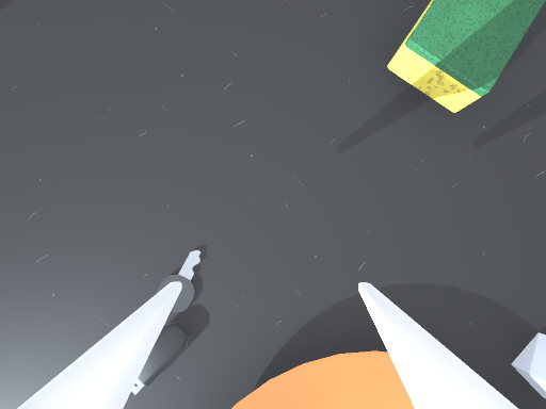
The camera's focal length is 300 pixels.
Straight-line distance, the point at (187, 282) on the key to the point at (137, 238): 44mm.
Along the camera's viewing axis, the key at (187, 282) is 188mm out.
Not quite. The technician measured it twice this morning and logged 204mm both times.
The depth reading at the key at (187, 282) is 204mm.
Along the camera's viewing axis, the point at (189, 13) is 227mm out.
